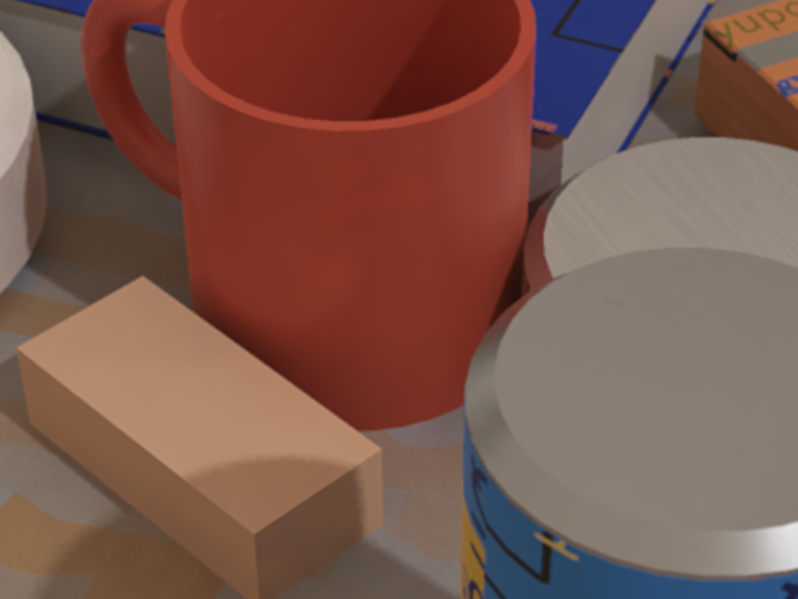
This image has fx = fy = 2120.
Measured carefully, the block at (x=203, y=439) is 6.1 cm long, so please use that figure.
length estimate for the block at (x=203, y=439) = 6.1 cm
